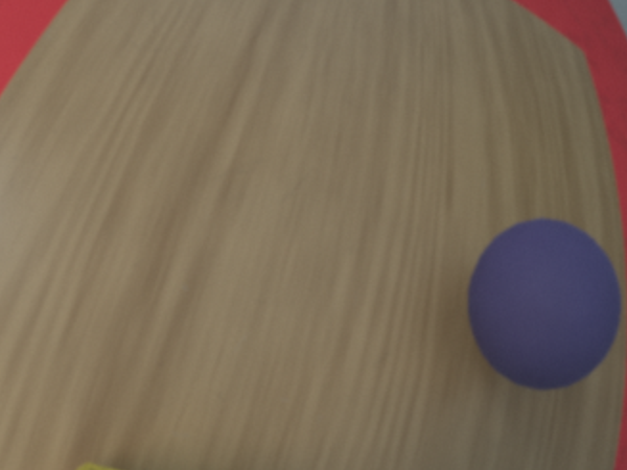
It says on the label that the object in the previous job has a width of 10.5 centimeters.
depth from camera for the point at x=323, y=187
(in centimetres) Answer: 19.4 centimeters
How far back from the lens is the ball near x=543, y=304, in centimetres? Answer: 14.3 centimeters
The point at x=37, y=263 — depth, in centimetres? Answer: 14.2 centimeters
